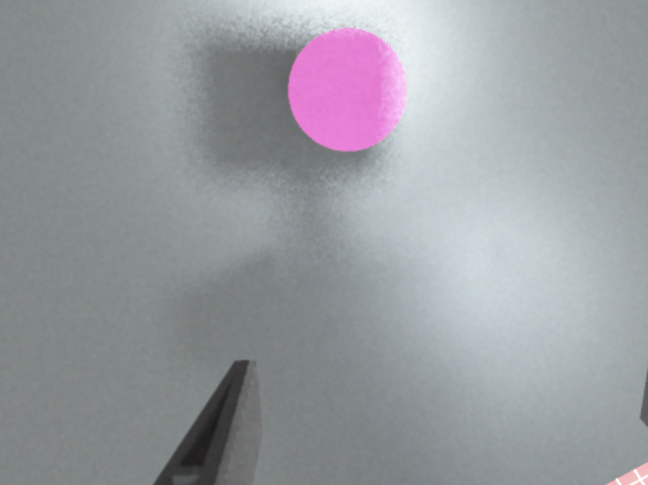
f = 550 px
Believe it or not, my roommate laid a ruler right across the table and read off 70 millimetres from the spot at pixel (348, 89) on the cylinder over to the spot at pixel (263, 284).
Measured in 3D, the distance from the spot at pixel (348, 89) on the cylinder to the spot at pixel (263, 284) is 70 millimetres.
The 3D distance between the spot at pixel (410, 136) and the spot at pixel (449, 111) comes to 13 millimetres.
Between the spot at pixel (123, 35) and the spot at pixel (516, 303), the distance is 141 millimetres.
